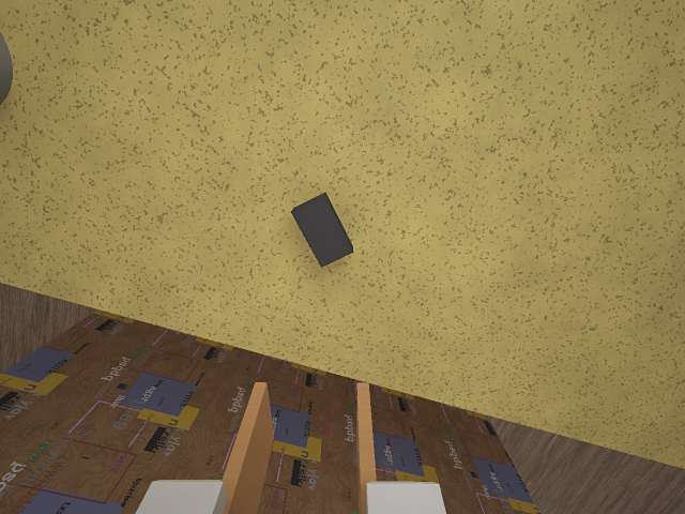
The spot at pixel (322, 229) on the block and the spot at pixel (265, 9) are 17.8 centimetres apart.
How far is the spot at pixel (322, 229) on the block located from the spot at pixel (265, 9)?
17.8 centimetres
